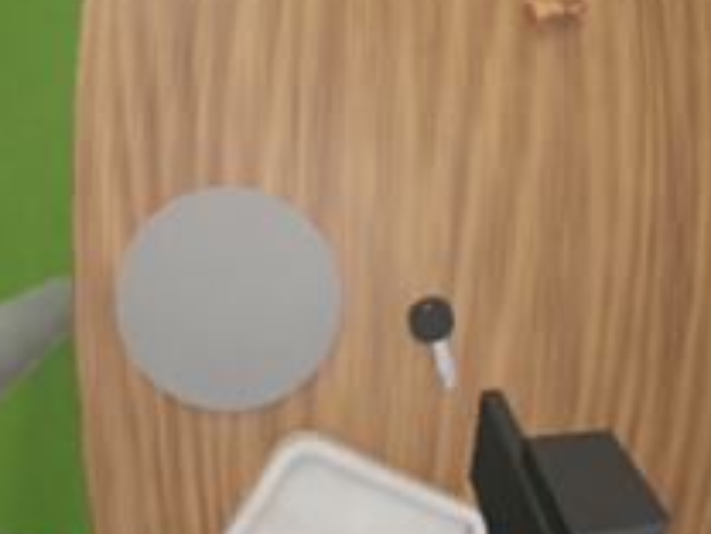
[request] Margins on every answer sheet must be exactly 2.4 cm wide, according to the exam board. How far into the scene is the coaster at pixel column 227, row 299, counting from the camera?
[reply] 26.8 cm
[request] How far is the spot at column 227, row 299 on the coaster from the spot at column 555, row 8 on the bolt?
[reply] 21.7 cm
